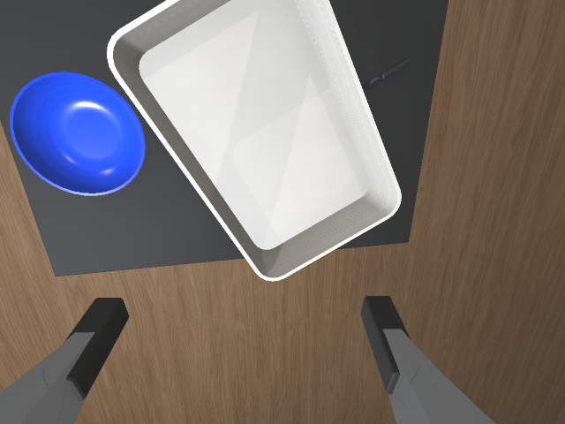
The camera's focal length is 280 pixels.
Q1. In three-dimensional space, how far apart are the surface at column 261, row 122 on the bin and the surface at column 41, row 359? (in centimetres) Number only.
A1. 160.6

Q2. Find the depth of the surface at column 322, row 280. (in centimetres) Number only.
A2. 138.7

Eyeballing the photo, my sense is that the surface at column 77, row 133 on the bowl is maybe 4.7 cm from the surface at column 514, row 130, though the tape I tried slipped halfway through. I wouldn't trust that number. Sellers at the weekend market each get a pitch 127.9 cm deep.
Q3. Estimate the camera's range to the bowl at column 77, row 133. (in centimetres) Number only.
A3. 33.3

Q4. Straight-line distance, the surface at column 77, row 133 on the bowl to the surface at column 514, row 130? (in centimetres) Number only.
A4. 164

